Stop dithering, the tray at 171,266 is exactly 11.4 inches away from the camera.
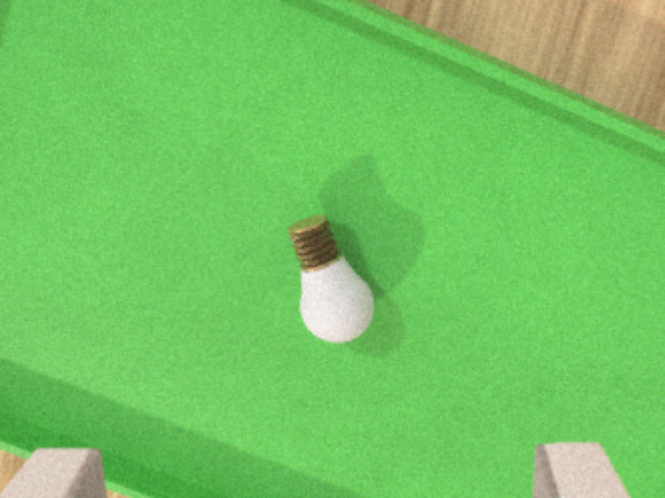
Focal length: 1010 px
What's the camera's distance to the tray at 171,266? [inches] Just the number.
11.4

